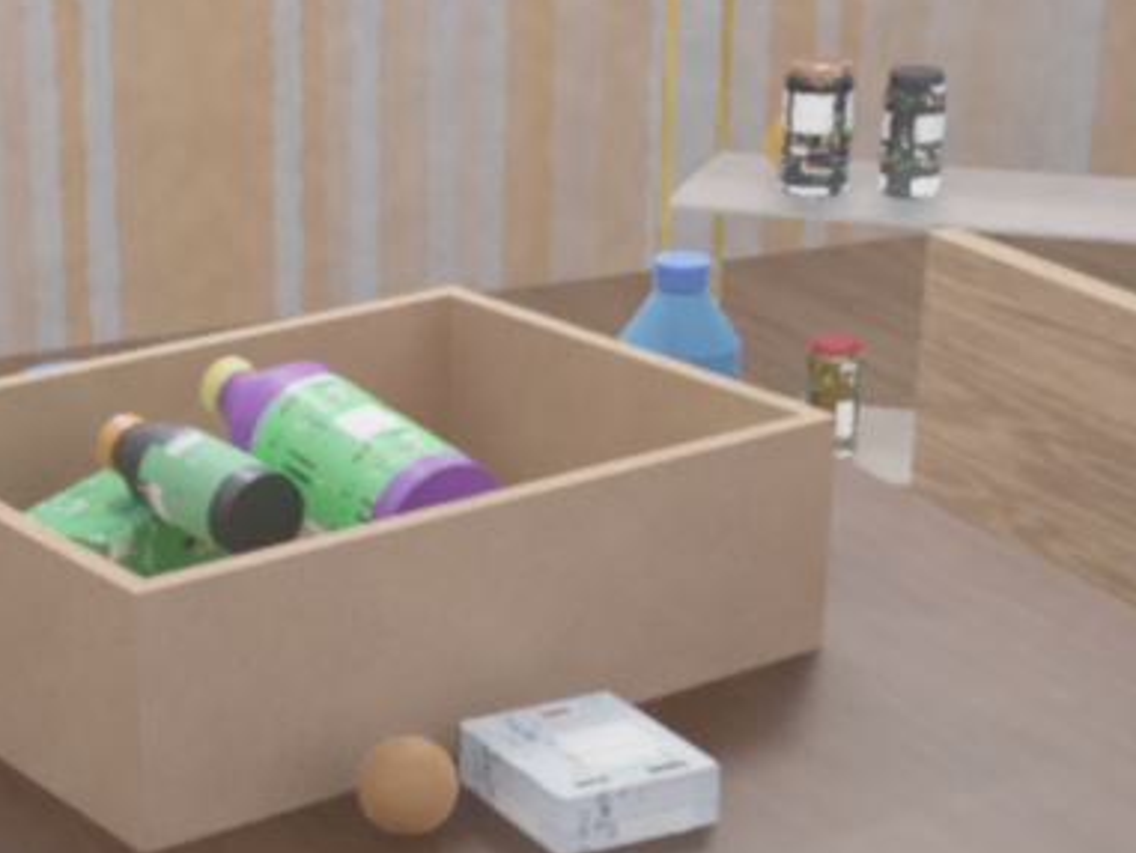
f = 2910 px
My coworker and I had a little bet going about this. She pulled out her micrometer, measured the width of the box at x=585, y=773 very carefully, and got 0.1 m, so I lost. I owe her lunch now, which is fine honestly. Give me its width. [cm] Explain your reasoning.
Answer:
Real size = 10.0 cm (as stated)
So the width is 10.0 cm.
